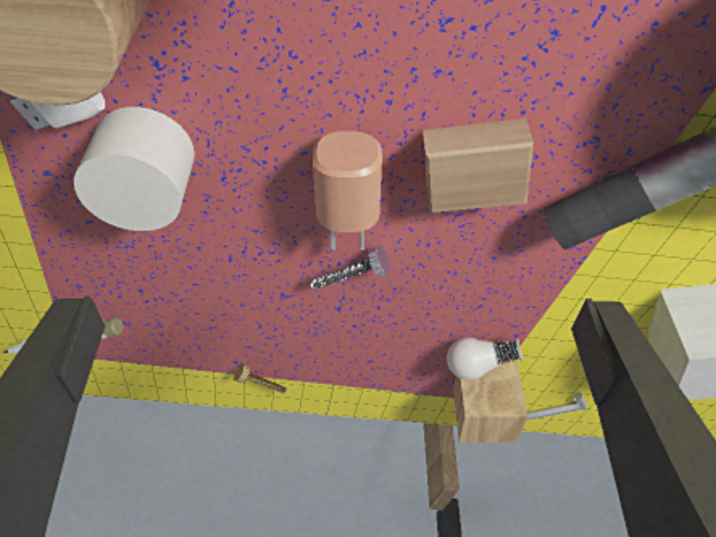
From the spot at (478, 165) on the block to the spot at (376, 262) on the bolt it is 0.074m.
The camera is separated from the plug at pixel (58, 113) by 0.22m.
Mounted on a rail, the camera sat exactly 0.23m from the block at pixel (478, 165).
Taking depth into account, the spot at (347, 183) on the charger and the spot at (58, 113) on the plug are 0.113m apart.
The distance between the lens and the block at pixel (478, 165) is 0.23m.
